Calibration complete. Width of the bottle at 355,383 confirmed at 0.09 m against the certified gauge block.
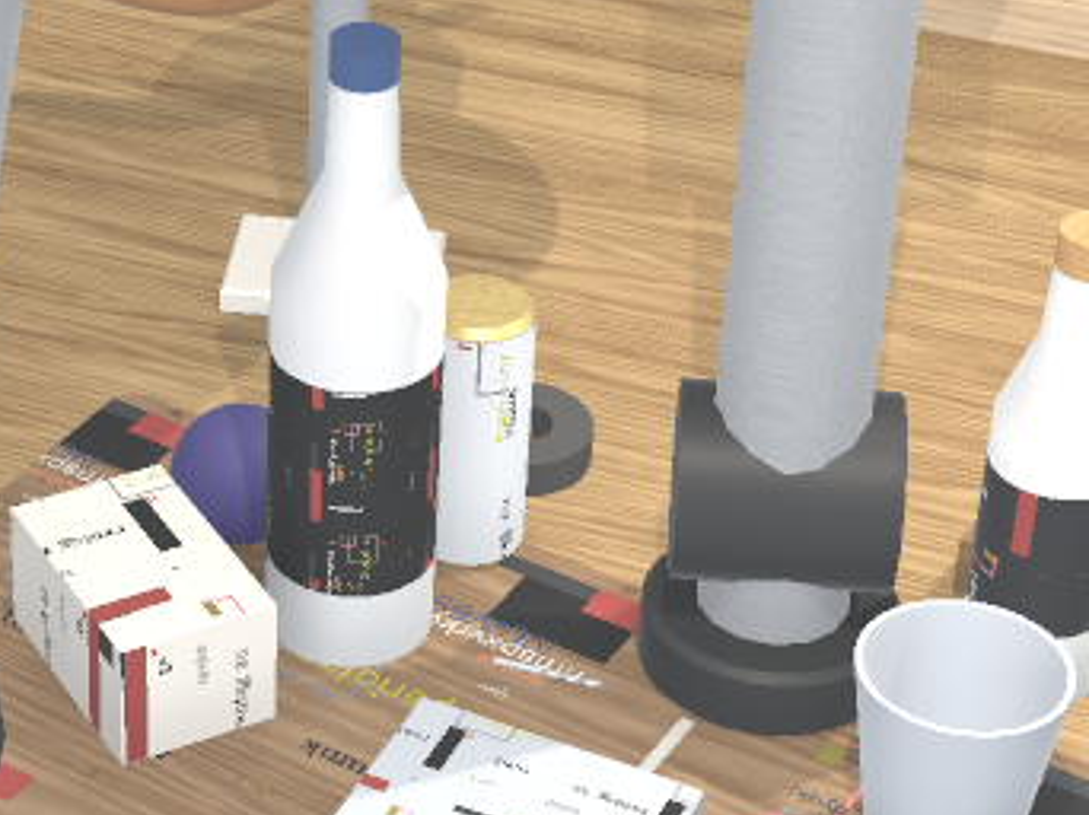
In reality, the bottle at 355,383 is 0.09 m wide.
